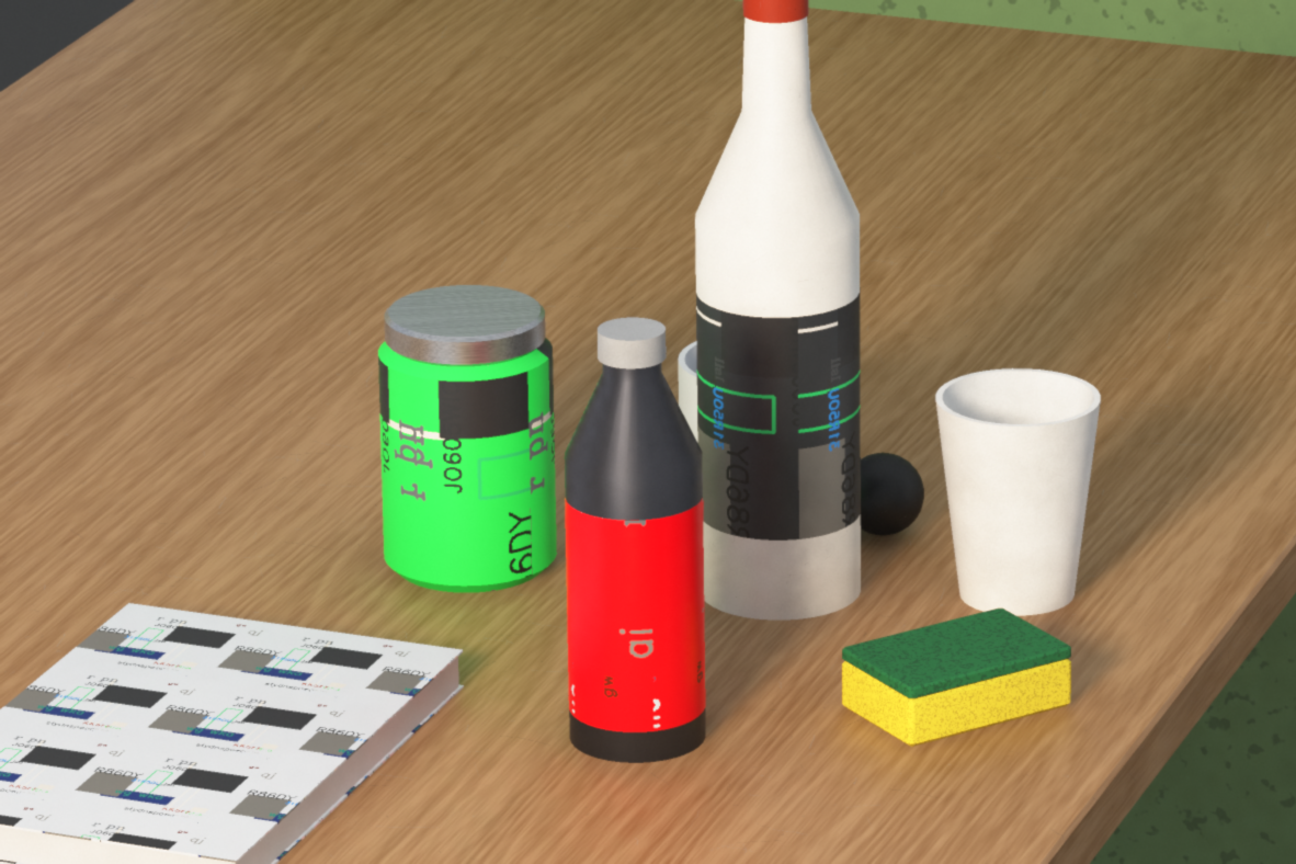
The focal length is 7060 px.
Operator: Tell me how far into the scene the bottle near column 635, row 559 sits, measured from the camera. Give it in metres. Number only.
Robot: 3.1
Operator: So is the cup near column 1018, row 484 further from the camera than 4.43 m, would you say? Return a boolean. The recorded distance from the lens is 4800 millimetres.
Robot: true
